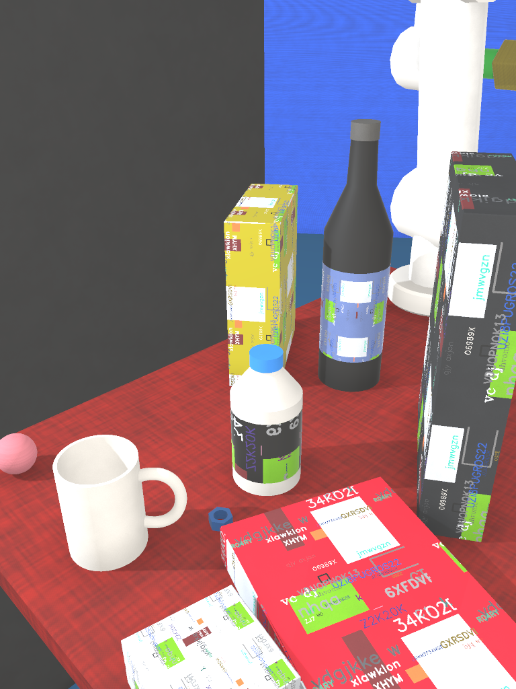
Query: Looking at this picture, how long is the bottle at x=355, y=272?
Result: 12 in.
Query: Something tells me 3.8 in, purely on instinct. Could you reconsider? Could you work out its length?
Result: 12 in.
